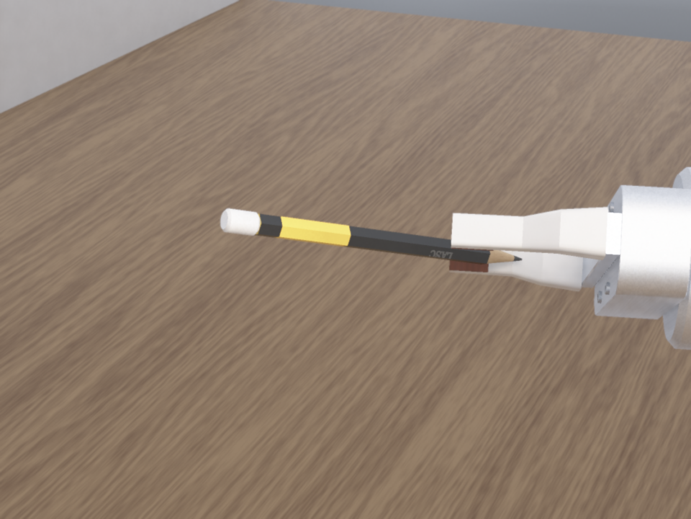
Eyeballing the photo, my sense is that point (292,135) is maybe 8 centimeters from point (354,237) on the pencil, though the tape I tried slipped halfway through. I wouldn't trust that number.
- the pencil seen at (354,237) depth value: 75 centimeters
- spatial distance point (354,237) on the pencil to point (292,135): 350 centimeters
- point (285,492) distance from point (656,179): 159 centimeters
